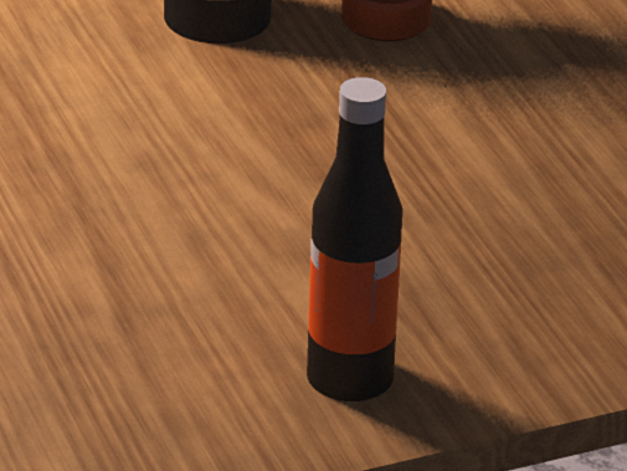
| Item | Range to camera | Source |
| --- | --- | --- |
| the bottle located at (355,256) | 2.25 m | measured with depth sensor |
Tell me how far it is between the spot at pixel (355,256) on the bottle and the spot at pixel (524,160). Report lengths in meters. 0.39
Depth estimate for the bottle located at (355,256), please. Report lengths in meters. 2.25
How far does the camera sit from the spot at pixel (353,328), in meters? 2.29
